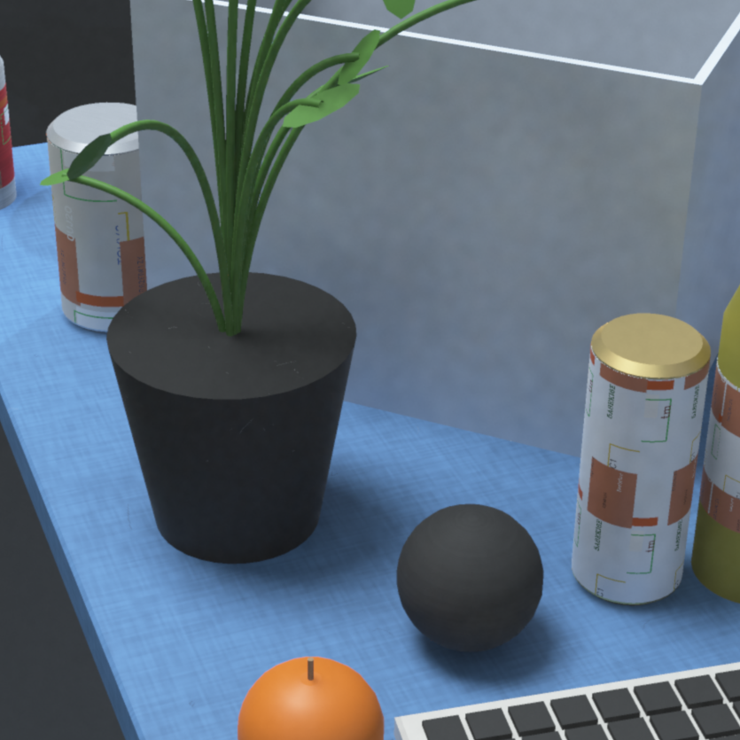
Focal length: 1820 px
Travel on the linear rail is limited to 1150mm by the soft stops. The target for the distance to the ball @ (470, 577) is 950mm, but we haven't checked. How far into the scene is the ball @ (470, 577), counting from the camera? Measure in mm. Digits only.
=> 792
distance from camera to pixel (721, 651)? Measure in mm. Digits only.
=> 834
